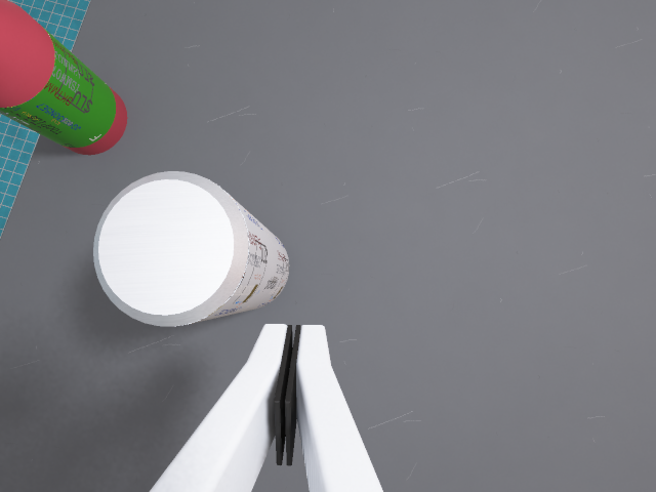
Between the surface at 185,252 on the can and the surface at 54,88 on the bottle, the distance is 5.7 inches.
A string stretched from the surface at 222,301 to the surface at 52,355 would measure 7.7 inches.
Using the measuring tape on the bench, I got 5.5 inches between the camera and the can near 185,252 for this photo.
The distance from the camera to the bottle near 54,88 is 8.5 inches.
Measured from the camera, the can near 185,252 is 5.5 inches away.
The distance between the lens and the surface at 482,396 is 10.3 inches.
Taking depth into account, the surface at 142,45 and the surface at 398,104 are 7 inches apart.
